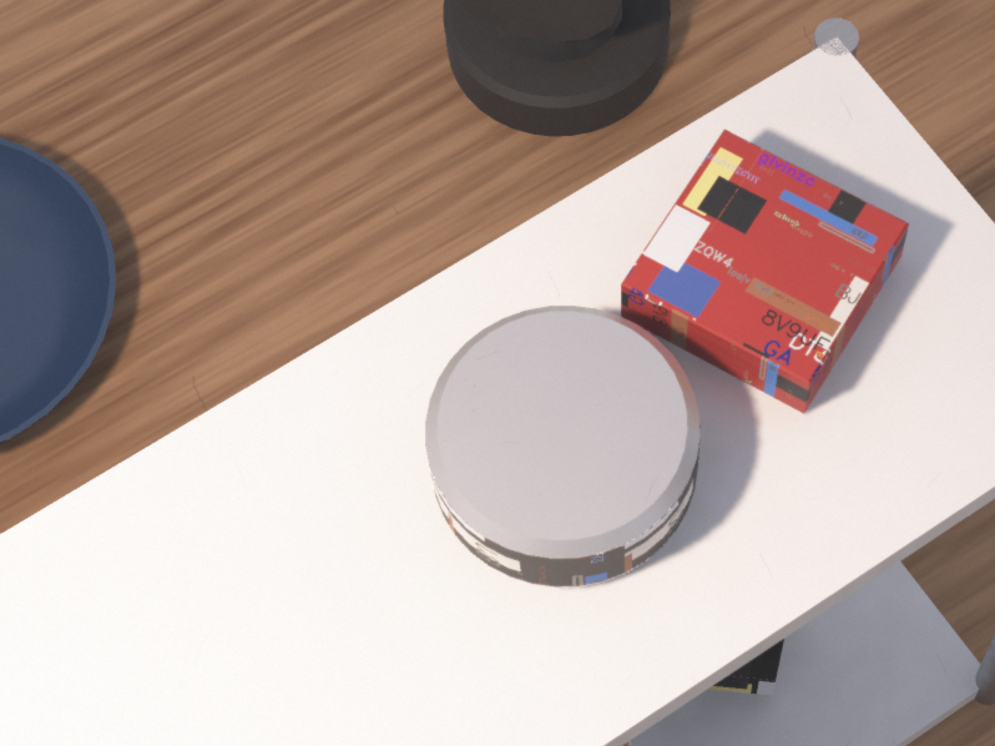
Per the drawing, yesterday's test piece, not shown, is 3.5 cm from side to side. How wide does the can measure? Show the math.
Depth ≈ 69.6 cm
Endpoints: (425, 446), (698, 446)
Apparent size = 698 - 425 = 273 px
Focal length ≈ 2270 px
Physical size = depth · apparent size / focal length = 69.6 · 273 / 2270 = 8.4 cm
